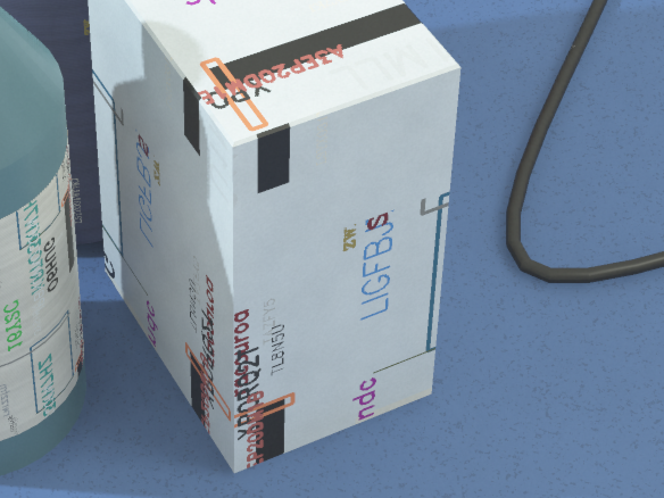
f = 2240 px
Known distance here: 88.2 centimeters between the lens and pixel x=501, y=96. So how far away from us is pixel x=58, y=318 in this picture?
The camera is 71.6 centimeters from pixel x=58, y=318.
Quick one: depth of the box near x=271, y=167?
Depth: 65.4 centimeters.
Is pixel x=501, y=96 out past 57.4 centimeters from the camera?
Yes.
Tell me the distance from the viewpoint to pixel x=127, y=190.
The depth is 74.9 centimeters.
